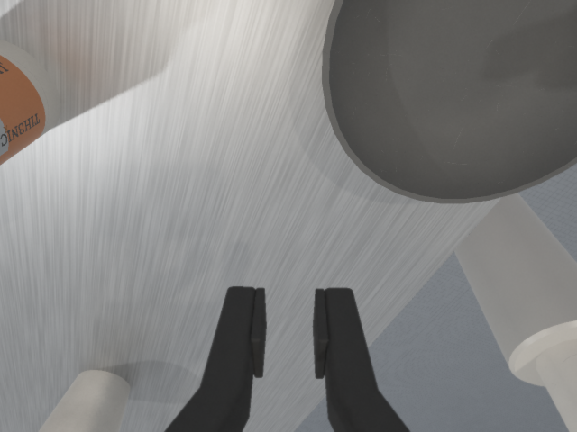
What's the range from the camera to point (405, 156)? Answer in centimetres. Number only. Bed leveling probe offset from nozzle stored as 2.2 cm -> 19.2
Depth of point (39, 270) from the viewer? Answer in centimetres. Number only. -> 28.3
